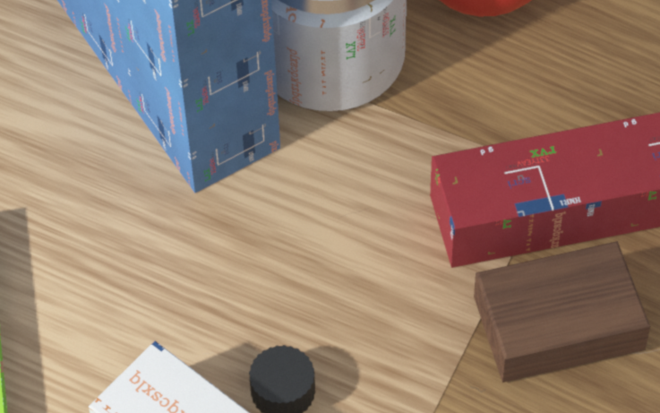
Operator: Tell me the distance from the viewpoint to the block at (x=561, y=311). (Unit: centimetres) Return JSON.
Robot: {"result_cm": 106.1}
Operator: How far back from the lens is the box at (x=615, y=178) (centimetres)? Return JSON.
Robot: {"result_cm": 108.8}
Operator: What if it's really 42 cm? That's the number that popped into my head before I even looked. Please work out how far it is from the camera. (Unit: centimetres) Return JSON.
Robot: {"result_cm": 108.8}
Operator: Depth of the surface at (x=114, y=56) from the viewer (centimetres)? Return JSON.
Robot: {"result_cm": 114.6}
